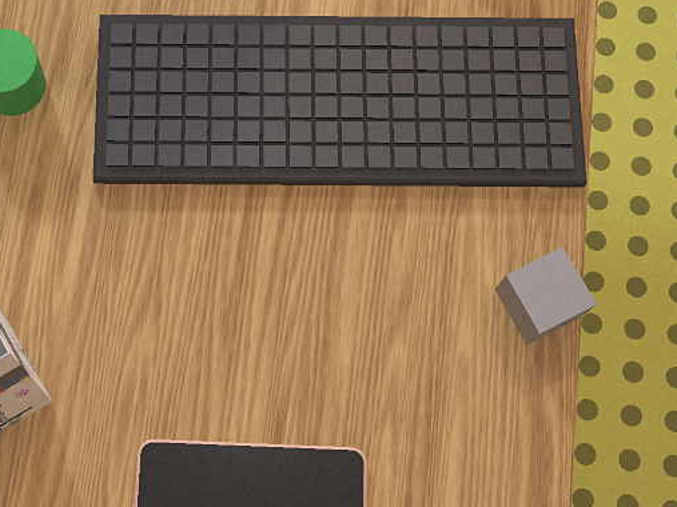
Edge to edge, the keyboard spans 131 mm.
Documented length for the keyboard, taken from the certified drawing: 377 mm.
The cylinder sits 1077 mm from the camera.
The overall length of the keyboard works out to 377 mm.
